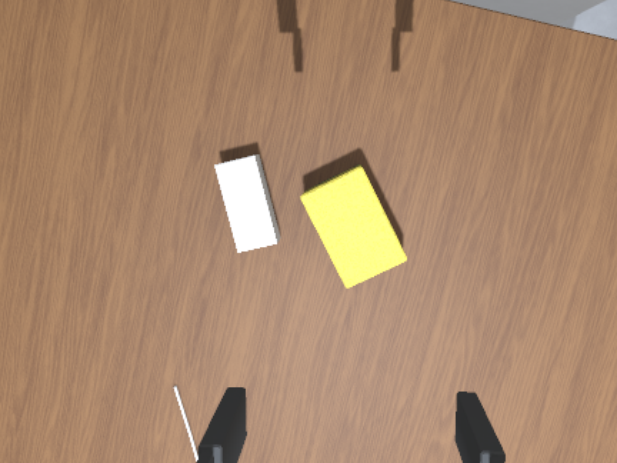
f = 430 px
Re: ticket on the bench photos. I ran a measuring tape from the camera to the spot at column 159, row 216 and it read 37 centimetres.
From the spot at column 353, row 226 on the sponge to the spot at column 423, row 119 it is 10 centimetres.
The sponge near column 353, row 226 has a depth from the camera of 33 centimetres.
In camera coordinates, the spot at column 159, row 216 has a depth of 37 centimetres.
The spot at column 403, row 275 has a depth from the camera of 36 centimetres.
